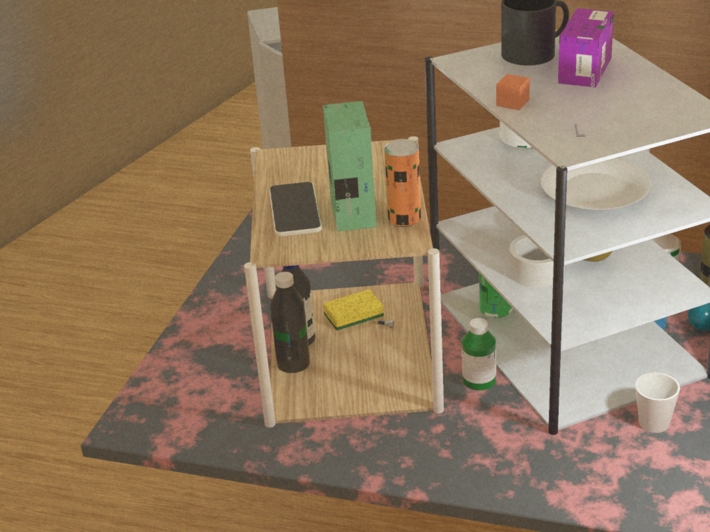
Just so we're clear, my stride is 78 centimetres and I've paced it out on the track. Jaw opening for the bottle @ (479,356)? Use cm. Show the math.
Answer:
Depth ≈ 213.3 cm
Edges: (462, 354), (495, 354)
Span in pixels = 495 − 462 = 33 px
Focal length ≈ 1270 px
True span = depth × span in pixels / focal length = 213.3 × 33 / 1270 = 5.5 cm
